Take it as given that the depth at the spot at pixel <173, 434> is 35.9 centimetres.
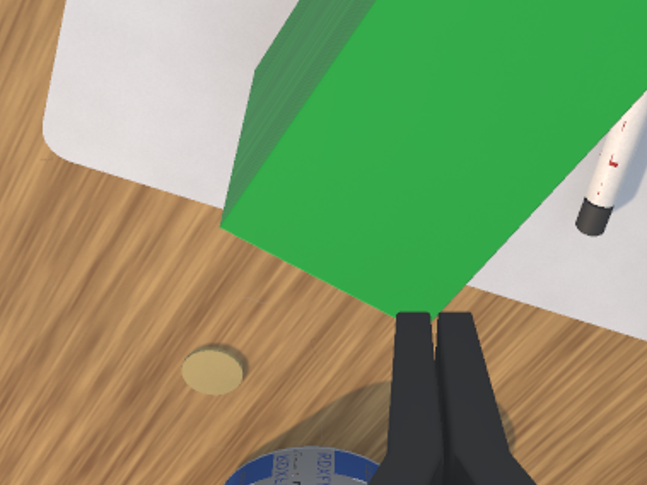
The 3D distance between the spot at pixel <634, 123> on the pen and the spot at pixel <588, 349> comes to 10.2 centimetres.
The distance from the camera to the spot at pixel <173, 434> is 35.9 centimetres.
